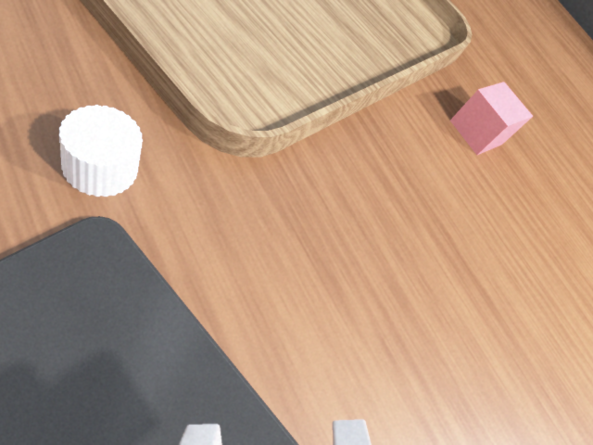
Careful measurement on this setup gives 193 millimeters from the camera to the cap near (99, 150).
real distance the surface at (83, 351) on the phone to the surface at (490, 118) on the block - 253 millimeters
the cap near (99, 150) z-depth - 193 millimeters
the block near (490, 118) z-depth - 295 millimeters
